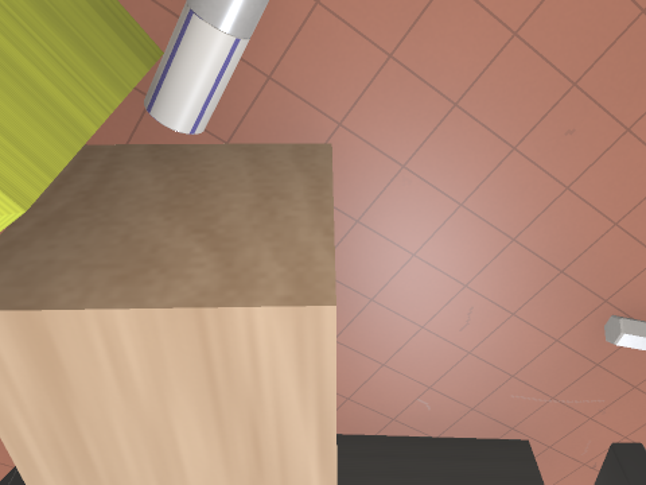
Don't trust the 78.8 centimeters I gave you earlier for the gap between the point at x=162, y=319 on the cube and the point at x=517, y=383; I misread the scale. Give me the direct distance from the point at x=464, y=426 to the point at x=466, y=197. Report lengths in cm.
7.1
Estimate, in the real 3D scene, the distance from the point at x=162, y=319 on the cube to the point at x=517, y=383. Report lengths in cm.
10.3
